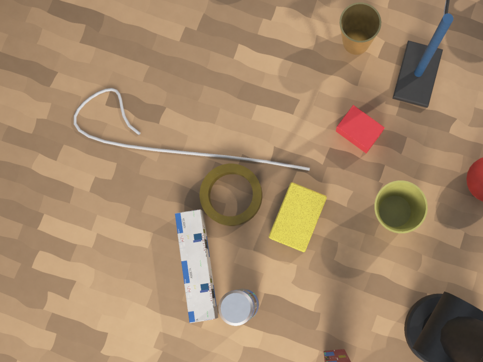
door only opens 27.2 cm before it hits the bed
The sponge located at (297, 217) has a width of 6.6 cm.
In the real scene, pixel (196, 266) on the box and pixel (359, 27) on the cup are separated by 50.3 cm, point to point.
